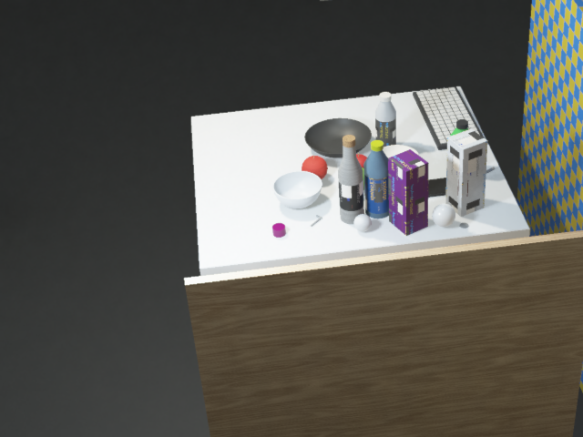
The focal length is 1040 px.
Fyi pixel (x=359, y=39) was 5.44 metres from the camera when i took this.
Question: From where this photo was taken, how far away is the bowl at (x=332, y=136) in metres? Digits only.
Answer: 3.33

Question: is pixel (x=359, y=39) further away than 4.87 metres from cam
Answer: Yes

